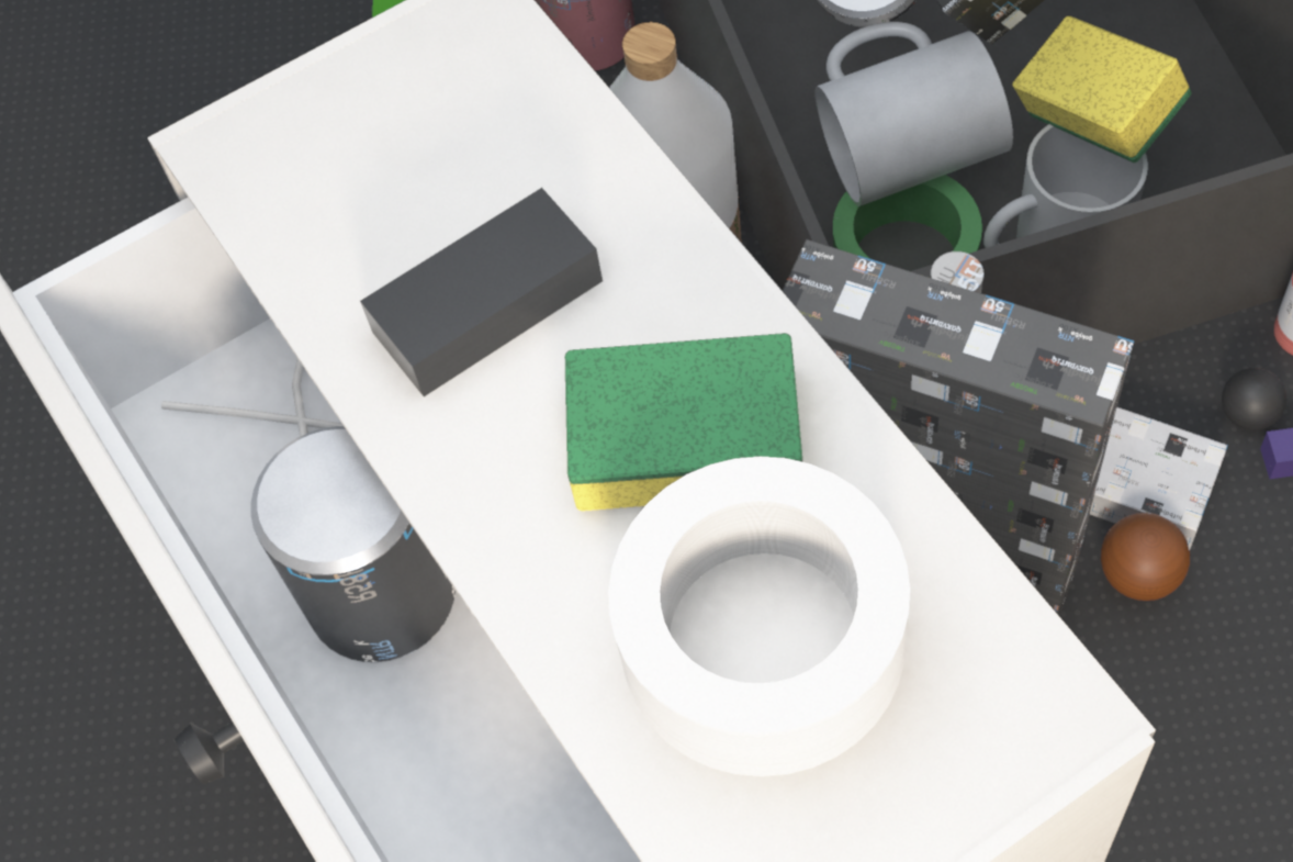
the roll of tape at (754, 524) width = 11 centimeters
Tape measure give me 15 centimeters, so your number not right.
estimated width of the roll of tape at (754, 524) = 15 centimeters
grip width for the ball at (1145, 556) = 7 centimeters
